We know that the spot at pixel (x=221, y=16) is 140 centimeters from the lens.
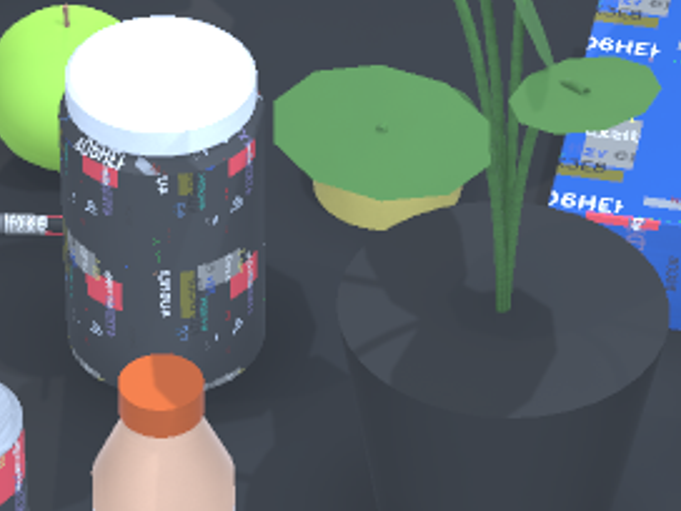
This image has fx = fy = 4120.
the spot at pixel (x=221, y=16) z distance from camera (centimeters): 140
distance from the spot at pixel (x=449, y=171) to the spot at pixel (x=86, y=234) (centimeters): 22
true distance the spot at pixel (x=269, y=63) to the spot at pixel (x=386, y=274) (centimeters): 23
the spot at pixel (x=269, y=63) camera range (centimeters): 138
